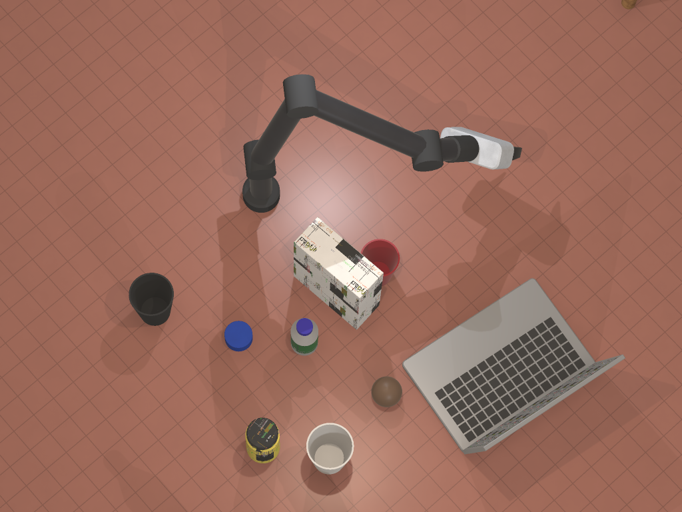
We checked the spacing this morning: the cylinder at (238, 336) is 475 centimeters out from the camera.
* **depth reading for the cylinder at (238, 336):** 475 centimeters
